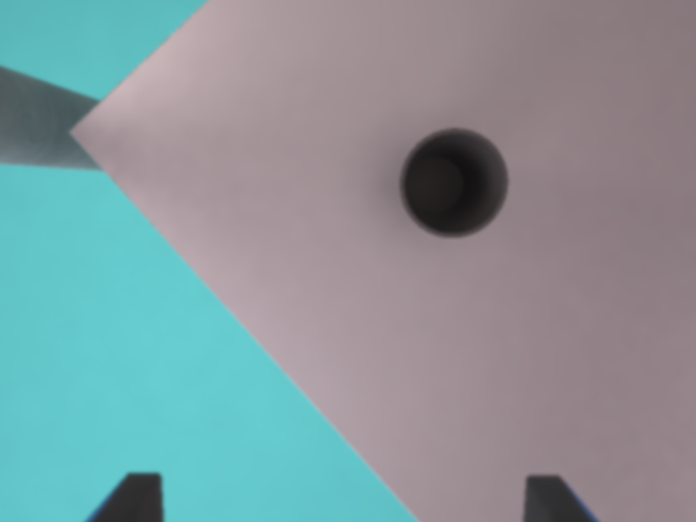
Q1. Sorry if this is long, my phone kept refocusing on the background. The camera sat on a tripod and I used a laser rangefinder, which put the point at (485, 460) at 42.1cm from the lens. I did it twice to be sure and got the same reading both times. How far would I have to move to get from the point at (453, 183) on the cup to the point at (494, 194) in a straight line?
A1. 6.3cm

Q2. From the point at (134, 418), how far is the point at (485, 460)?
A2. 103.9cm

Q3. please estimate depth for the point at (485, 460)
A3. 42.1cm

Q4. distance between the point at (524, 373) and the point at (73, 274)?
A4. 108.1cm

